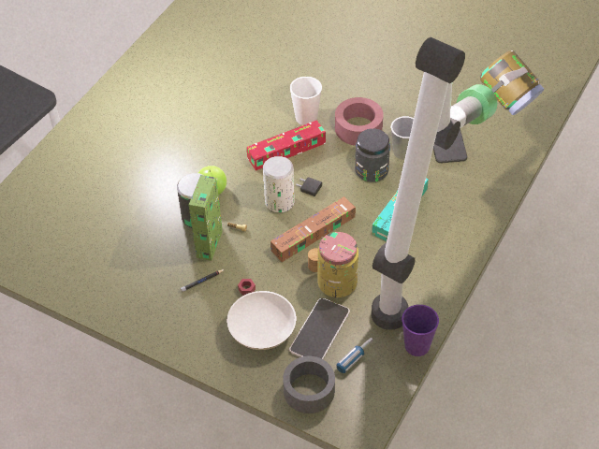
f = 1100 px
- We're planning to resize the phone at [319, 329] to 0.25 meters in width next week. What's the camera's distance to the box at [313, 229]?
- Roughly 2.38 meters.
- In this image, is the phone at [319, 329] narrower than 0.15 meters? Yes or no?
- Yes.
